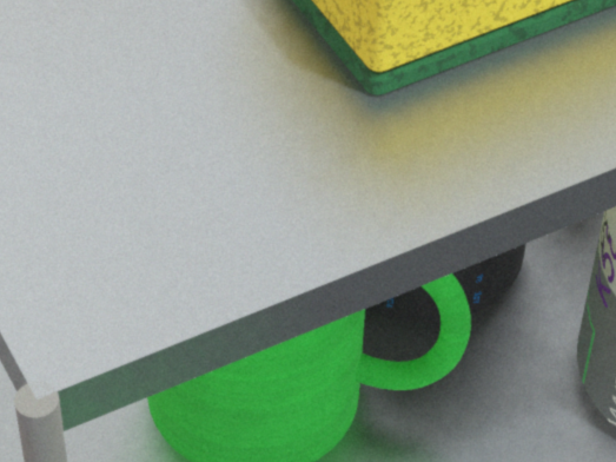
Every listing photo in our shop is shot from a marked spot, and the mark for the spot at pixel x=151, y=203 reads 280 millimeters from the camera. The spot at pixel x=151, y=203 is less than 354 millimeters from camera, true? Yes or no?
yes
